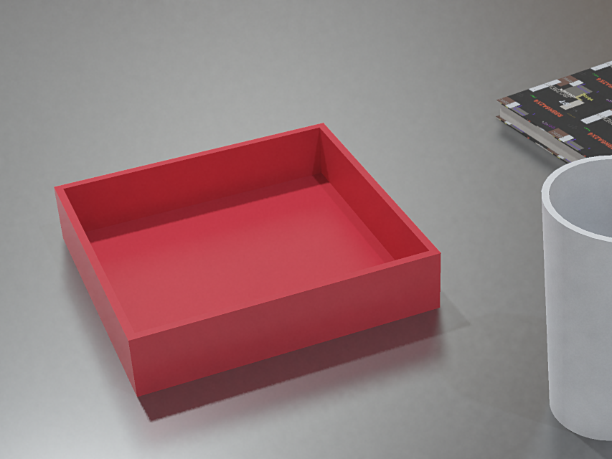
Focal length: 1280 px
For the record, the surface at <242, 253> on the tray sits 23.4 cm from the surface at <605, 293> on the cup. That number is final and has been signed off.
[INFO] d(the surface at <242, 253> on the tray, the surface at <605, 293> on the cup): 23.4 cm.
